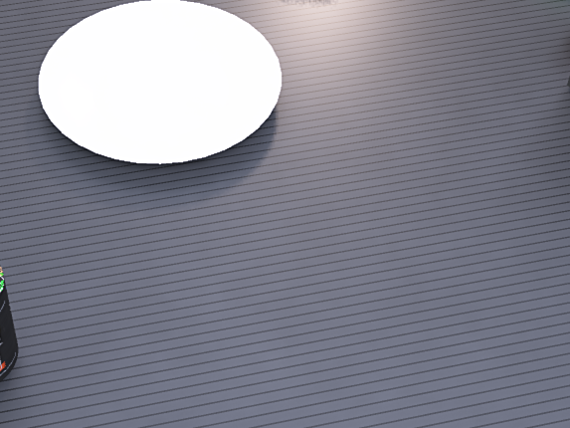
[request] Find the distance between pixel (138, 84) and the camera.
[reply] That's 101 centimeters.
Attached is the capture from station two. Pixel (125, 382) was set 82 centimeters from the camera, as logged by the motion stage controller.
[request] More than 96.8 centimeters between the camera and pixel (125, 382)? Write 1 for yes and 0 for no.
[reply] 0
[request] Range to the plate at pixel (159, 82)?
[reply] 101.2 centimeters from the camera.
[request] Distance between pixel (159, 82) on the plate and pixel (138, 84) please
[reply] I get 1.7 centimeters.
